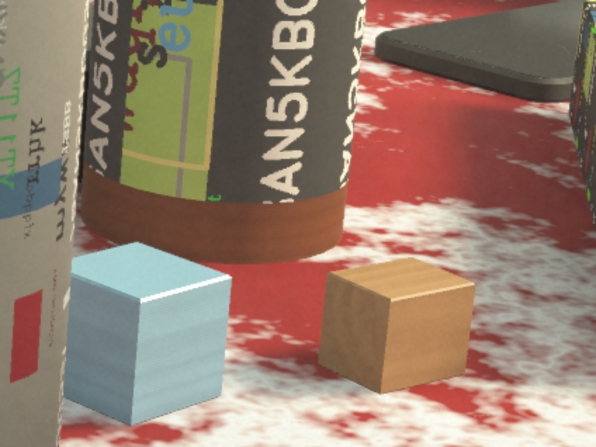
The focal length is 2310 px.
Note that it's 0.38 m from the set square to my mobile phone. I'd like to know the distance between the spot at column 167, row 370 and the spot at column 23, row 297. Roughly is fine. 0.14 m
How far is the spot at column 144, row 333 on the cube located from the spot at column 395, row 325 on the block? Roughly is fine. 0.06 m
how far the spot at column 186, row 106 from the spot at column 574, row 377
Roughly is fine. 0.11 m
